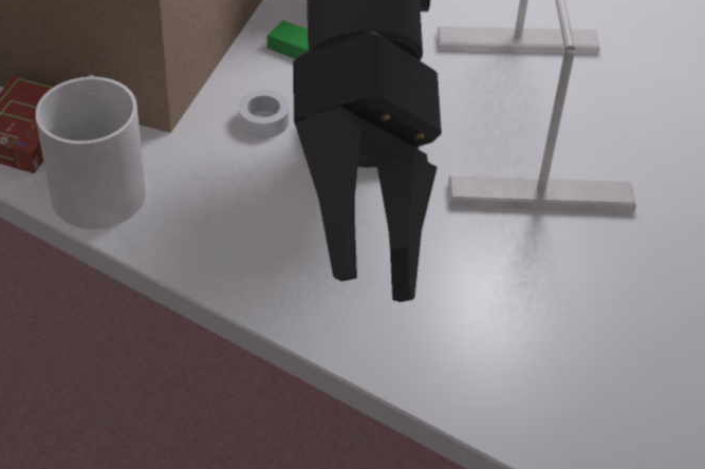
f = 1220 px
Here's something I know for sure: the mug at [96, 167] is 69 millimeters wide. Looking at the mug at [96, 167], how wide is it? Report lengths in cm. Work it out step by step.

Actual span = 6.9 cm (your figure)
There's nothing to calculate: the width is 6.9 cm.
